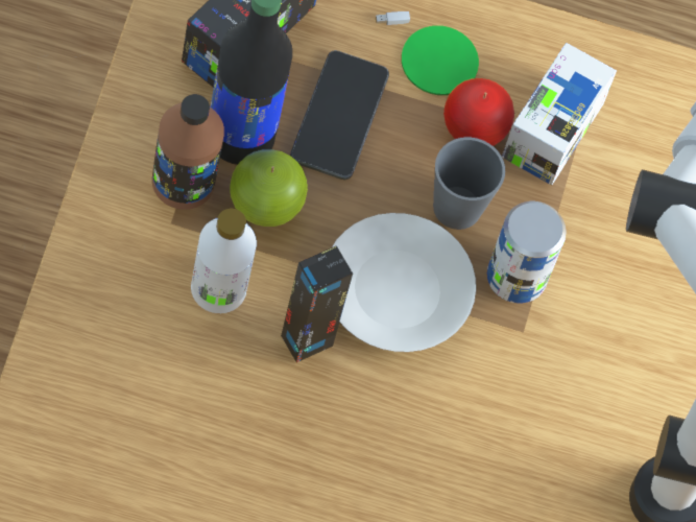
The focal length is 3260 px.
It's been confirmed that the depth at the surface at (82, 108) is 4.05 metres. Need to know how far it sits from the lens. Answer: 4.05 metres.
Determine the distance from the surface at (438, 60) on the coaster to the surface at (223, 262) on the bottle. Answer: Straight line: 0.38 metres.
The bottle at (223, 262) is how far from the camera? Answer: It's 3.04 metres away.
